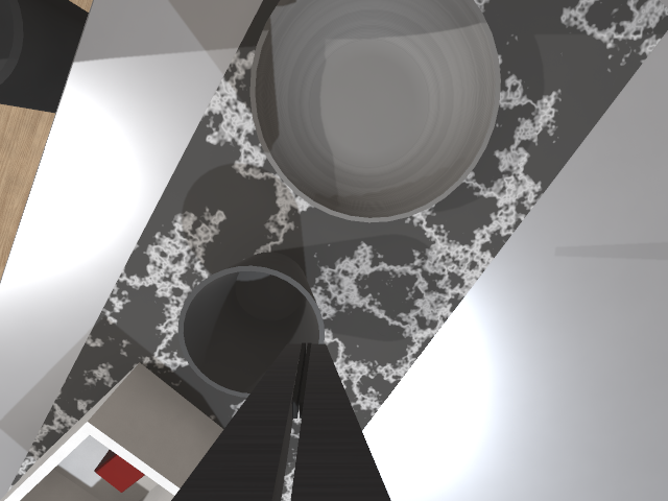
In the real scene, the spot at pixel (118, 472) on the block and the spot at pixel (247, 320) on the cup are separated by 15.6 centimeters, point to point.
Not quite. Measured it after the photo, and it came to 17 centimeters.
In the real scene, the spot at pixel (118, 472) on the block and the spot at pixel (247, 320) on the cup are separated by 17 centimeters, point to point.
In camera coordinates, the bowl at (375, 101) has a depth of 26.3 centimeters.
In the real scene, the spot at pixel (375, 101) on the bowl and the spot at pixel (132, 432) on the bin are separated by 30.2 centimeters, point to point.
